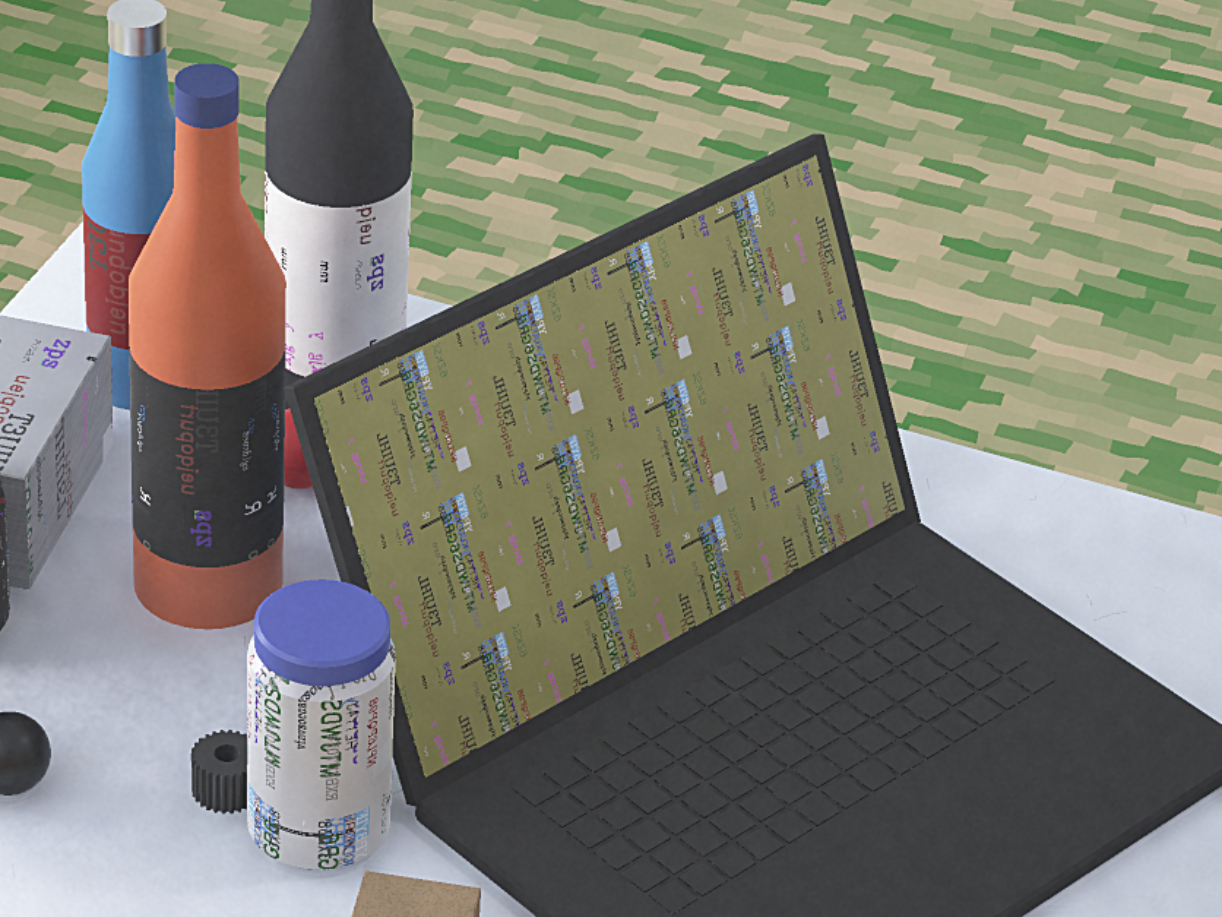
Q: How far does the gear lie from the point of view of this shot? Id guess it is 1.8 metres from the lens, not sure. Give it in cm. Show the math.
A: Physical size: about 2.6 cm
Opposite edges: (192, 772), (246, 772)
Apparent size = 246 - 192 = 54 px
Focal length: about 4090 px
Distance = focal length * physical size / apparent size = 4090 * 2.6 / 54 = 196.9 cm
